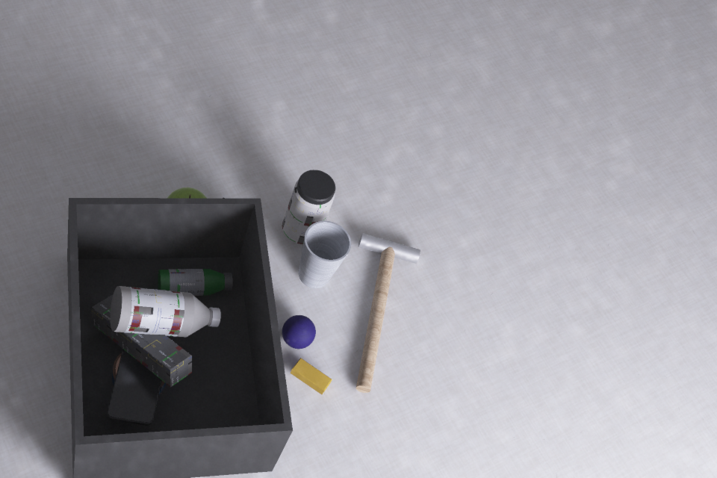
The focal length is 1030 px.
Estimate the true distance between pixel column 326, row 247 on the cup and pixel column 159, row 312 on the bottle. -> Going straight from pixel column 326, row 247 on the cup to pixel column 159, row 312 on the bottle covers 0.36 m.
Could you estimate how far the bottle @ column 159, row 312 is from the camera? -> The bottle @ column 159, row 312 has a depth from the camera of 1.56 m.
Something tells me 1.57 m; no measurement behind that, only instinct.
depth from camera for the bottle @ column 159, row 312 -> The camera depth at the bottle @ column 159, row 312 is 1.56 m.
